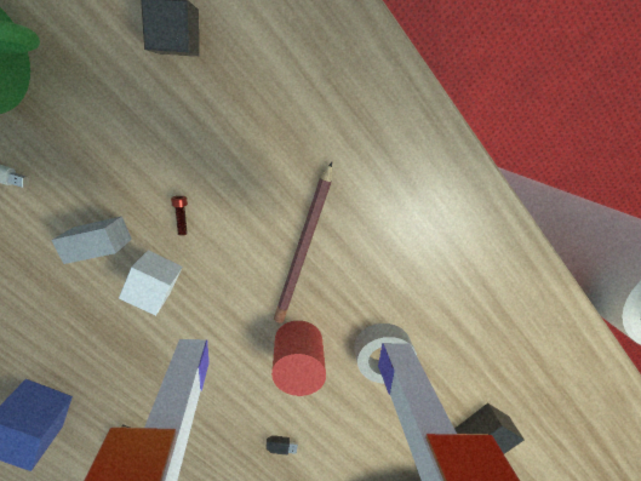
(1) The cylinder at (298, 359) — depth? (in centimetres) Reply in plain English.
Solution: Somewhere near 27.6 cm.
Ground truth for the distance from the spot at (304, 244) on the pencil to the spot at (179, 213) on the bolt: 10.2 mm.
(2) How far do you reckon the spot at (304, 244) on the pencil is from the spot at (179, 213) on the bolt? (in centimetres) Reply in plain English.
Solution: 10.2 mm can't be right. It looks like about 10.2 cm.
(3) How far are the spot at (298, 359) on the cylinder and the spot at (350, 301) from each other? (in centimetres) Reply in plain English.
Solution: Close to 6.8 cm.
